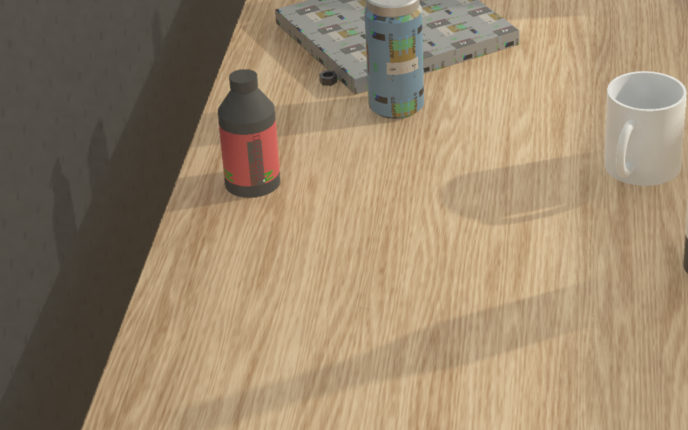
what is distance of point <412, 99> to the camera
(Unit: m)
1.97
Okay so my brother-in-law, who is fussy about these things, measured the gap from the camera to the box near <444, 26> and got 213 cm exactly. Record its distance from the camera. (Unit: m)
2.13
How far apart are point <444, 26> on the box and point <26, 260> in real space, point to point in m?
0.65
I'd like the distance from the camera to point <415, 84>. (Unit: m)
1.97
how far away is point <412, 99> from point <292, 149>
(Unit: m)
0.15
